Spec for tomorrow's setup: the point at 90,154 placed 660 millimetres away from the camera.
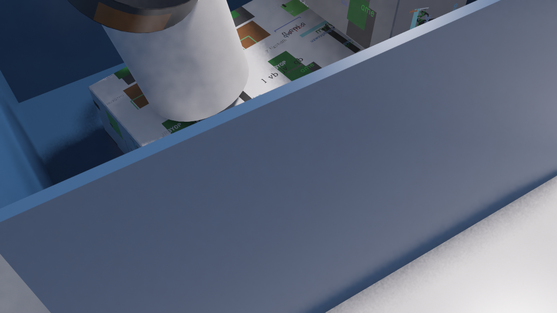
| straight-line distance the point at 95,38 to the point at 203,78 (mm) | 171 |
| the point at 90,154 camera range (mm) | 455 |
